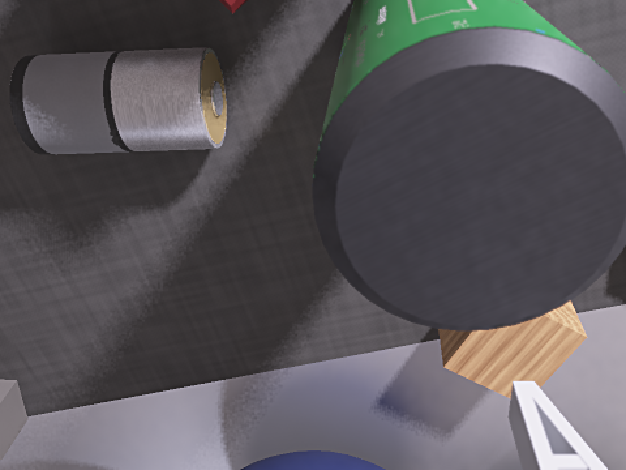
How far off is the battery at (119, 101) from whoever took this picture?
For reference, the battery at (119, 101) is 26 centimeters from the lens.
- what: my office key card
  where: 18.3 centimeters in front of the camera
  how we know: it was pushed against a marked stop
26 centimeters
